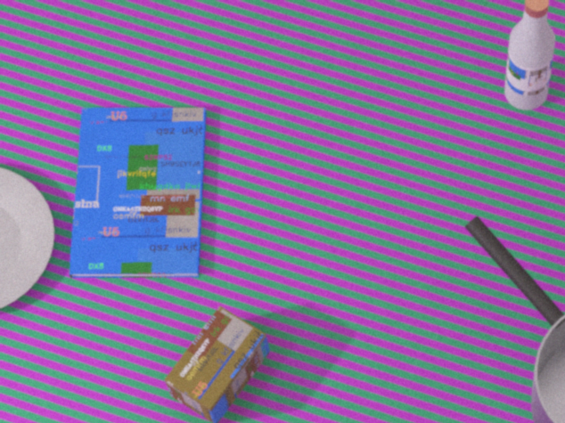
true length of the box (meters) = 0.13
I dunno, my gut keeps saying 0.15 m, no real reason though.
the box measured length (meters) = 0.13
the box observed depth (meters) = 2.13
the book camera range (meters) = 2.28
